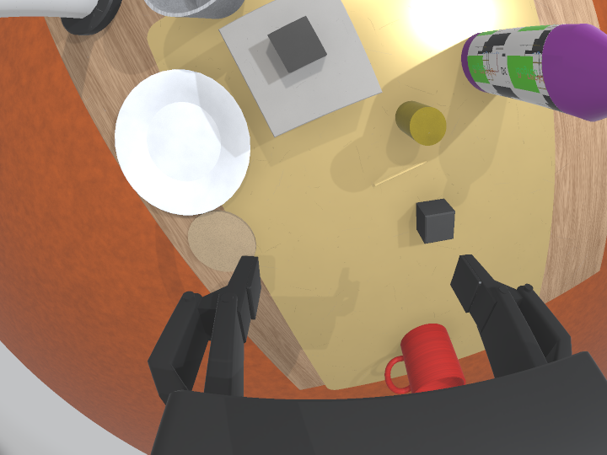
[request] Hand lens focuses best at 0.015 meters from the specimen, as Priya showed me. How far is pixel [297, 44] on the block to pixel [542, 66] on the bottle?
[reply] 0.174 meters
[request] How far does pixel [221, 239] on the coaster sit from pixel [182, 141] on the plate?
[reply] 0.129 meters
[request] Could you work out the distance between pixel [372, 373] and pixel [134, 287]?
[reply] 1.343 meters
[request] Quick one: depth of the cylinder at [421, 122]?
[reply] 0.237 meters
